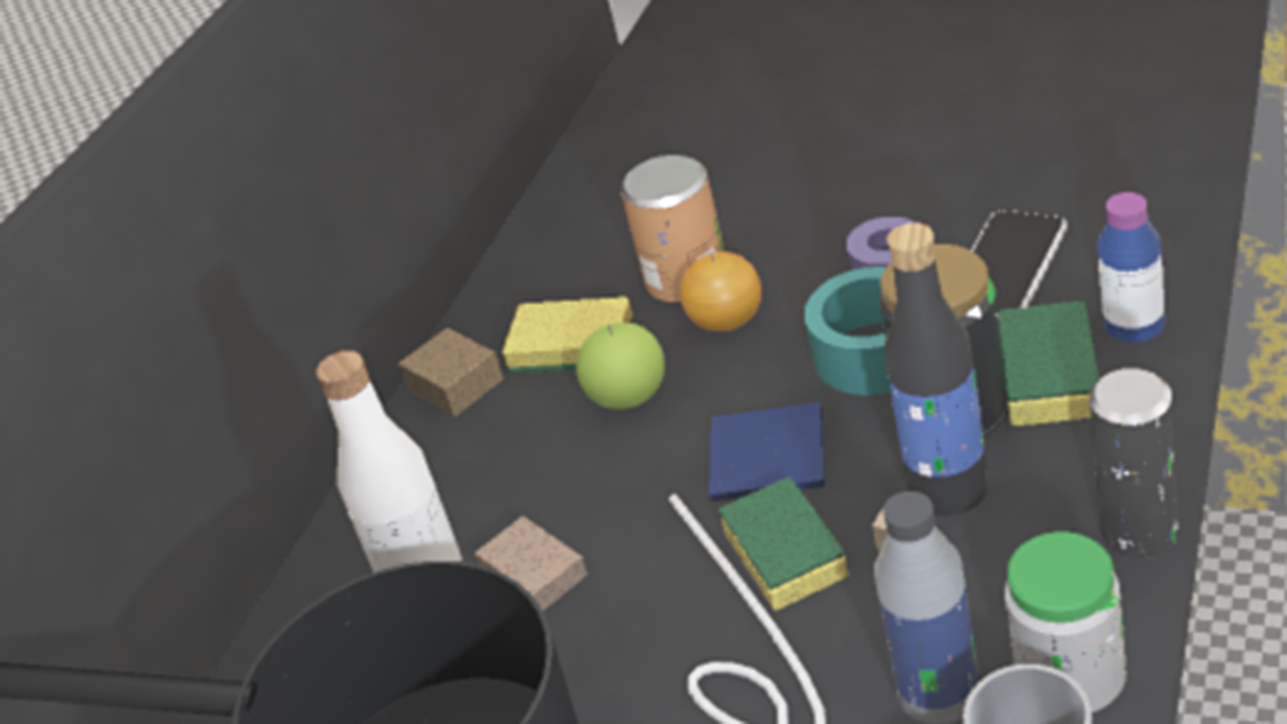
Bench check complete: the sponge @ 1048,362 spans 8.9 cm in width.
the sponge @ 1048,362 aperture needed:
8.9 cm
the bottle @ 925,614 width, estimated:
7 cm
